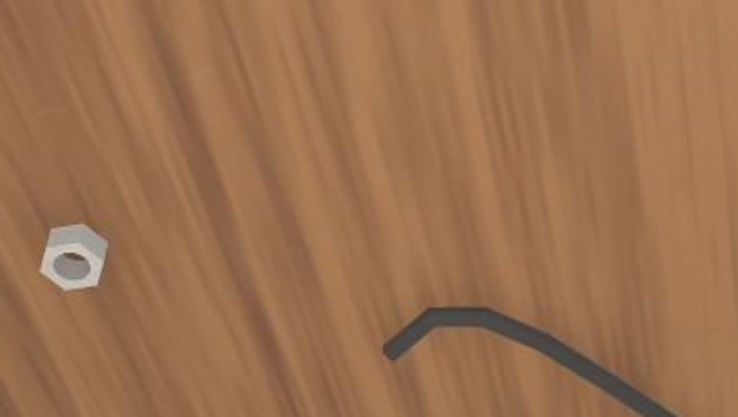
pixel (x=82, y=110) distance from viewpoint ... 34.7 centimetres
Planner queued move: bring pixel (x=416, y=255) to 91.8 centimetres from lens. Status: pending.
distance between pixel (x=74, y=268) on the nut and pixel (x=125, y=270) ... 1.4 centimetres
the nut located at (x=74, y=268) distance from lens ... 37.6 centimetres
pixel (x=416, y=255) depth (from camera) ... 37.9 centimetres
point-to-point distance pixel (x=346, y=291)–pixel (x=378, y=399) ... 4.6 centimetres
